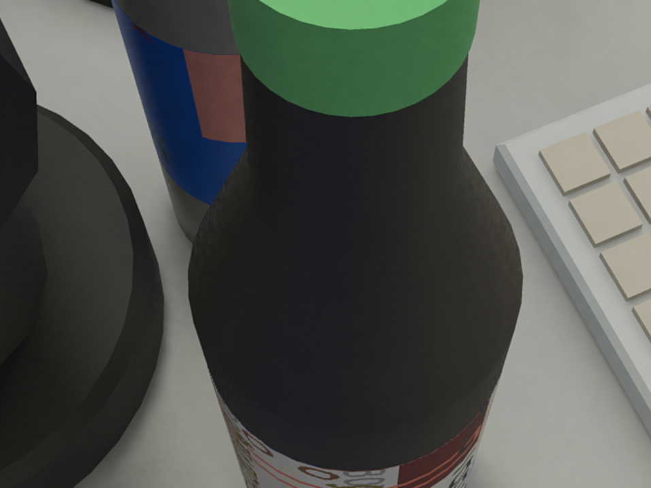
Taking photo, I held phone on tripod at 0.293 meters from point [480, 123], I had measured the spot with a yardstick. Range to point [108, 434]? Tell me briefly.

Measured from the camera, point [108, 434] is 0.25 meters away.

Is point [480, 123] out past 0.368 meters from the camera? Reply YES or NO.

NO

